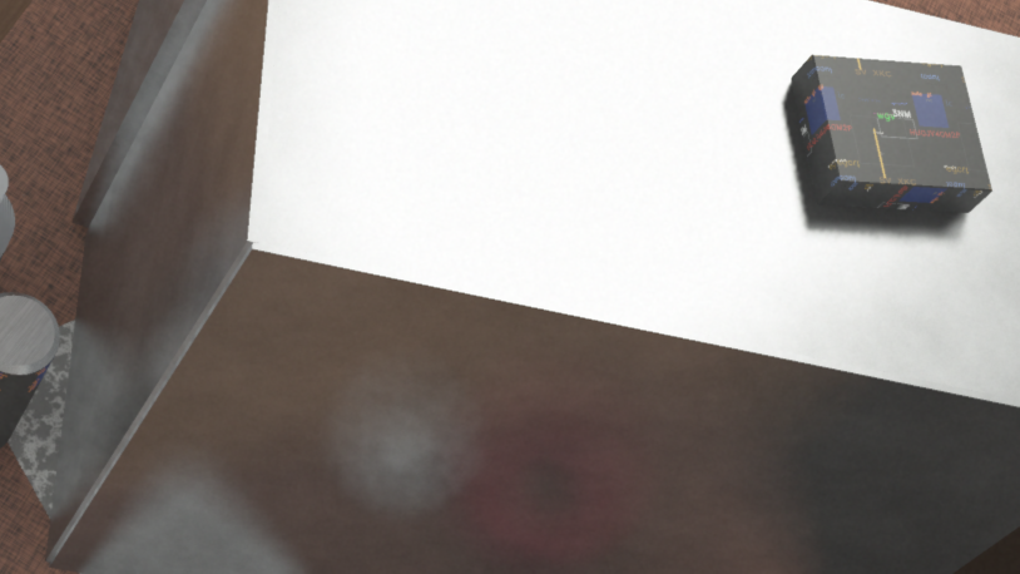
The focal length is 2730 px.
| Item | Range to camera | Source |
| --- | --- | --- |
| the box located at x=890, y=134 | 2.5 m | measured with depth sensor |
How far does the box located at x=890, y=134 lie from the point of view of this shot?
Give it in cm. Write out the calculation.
Depth ≈ 250.0 cm (given)
There's nothing to calculate: the depth is 250.0 cm.
